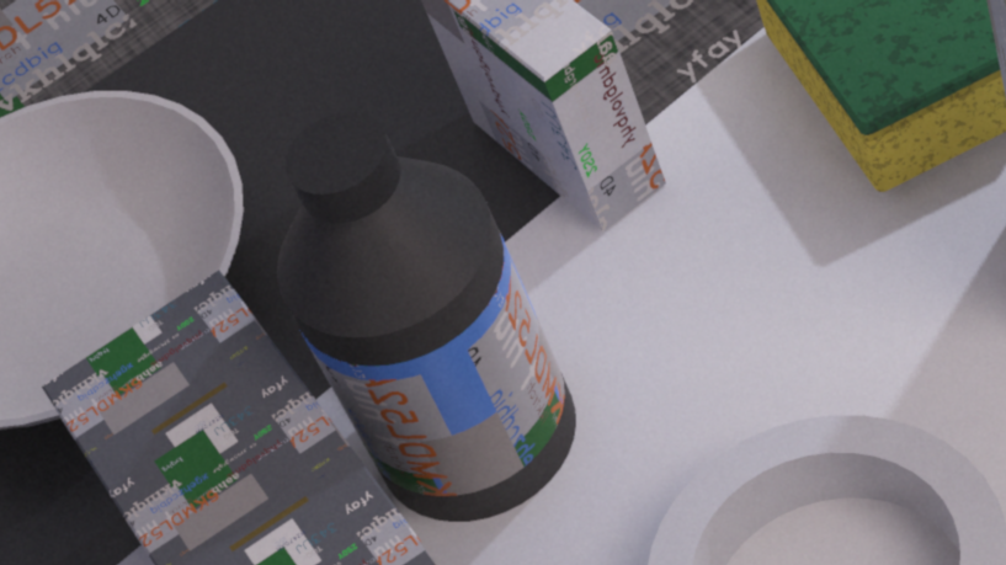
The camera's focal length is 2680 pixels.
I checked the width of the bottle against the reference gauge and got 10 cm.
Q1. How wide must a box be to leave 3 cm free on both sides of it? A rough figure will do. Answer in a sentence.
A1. It works out to 16 cm.

